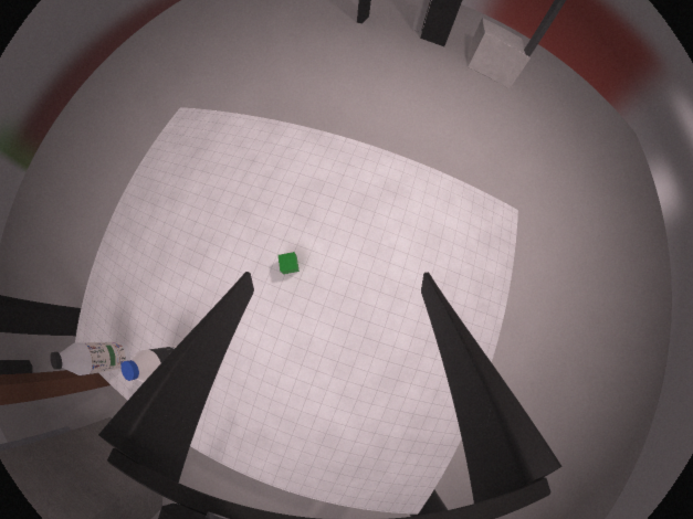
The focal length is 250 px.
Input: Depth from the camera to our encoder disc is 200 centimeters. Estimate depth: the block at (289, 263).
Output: 39.7 centimeters
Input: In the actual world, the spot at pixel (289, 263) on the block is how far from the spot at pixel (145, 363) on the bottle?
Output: 29.1 centimeters
